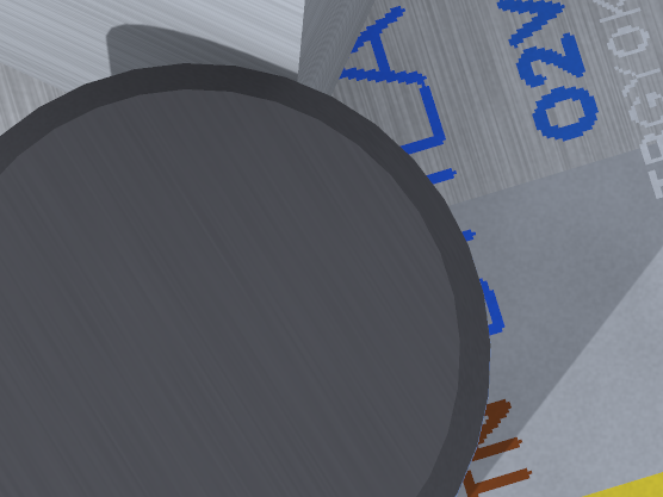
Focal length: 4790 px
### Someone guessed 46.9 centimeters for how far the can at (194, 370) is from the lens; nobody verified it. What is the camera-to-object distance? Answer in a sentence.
It's about 59.4 centimeters away.

